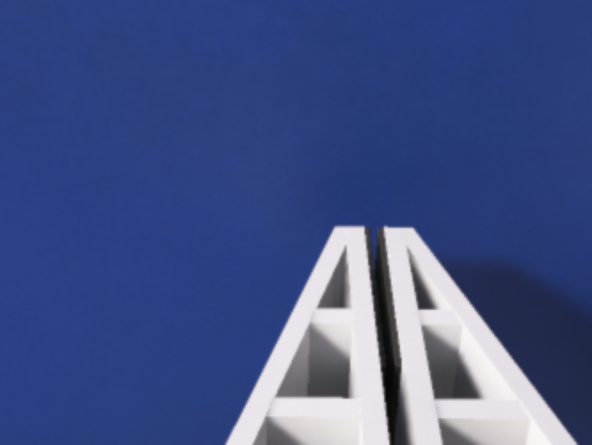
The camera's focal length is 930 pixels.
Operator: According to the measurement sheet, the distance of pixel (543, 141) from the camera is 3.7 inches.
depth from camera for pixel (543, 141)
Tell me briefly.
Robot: 3.7 inches.
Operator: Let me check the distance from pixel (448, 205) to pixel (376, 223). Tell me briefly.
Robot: Straight line: 0.3 inches.
